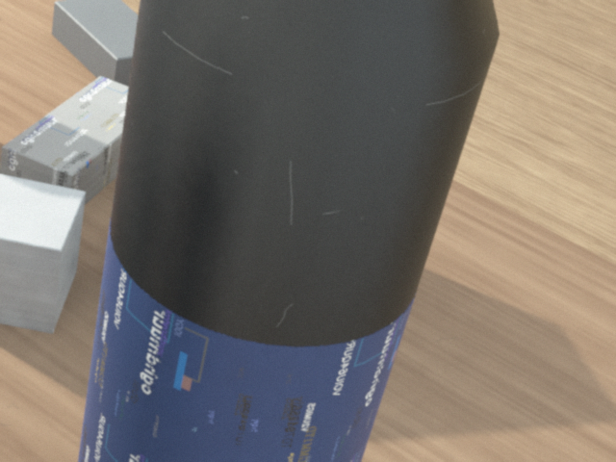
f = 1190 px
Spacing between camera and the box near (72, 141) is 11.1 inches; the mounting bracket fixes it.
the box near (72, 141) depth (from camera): 11.1 inches
